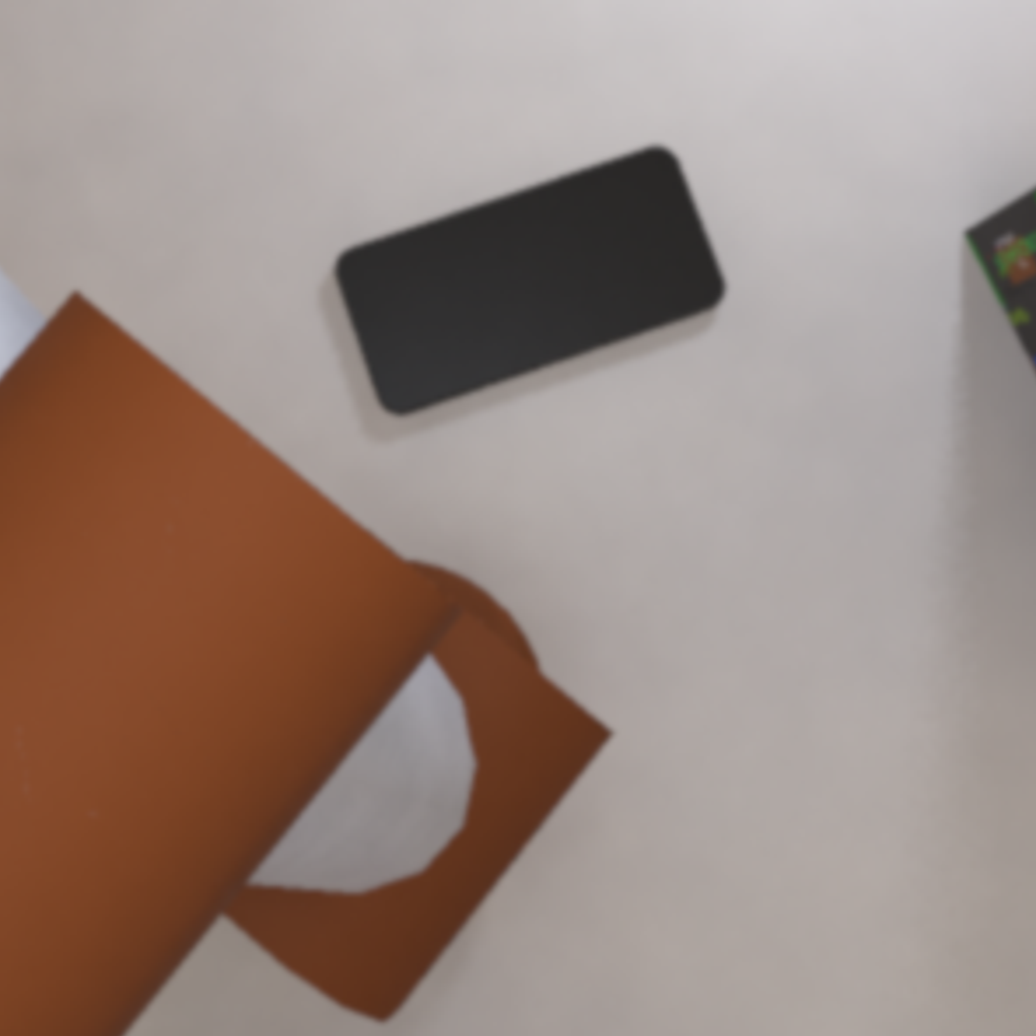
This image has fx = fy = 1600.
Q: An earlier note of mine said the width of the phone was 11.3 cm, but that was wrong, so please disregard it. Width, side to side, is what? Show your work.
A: Depth ~ 68.8 cm
Endpoints: (503, 199), (558, 361)
Apparent size = sqrt((558 - 503)**2 + (361 - 199)**2) = 171 px
Real size = depth * apparent size / focal length = 68.8 * 171 / 1600 = 7.4 cm
